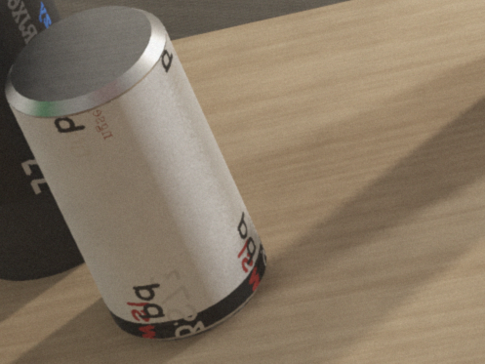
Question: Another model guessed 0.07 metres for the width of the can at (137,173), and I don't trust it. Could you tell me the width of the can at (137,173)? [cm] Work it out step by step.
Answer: Distance from the camera ≈ 155.6 cm
Opposite edges: (60, 211), (212, 137)
Span in pixels = sqrt((212 - 60)^2 + (211 - 137)^2) = 169 px
Focal length ≈ 4040 px
Real span = distance from the camera * span in pixels / focal length = 155.6 * 169 / 4040 = 6.5 cm
